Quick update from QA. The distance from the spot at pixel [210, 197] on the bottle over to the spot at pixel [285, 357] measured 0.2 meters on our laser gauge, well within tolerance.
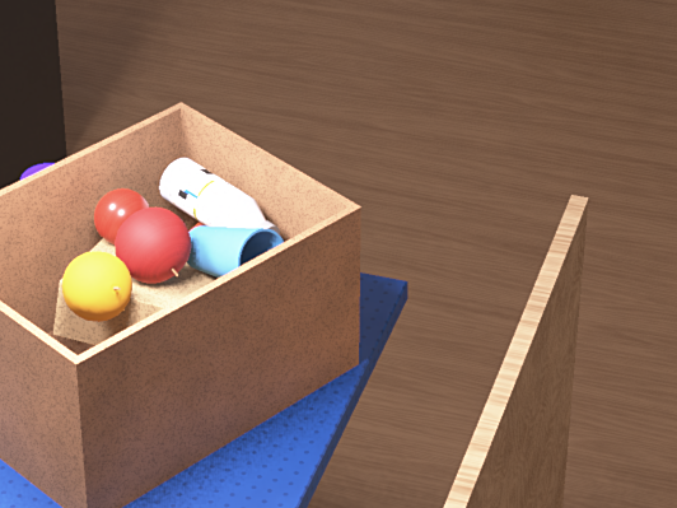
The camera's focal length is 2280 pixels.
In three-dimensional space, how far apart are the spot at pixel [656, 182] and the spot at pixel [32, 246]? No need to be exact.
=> 1.7 meters
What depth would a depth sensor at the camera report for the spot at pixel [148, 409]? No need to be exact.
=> 2.3 meters
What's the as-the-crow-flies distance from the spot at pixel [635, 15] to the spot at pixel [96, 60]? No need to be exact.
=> 1 meter
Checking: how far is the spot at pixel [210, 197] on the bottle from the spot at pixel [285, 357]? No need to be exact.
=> 0.2 meters
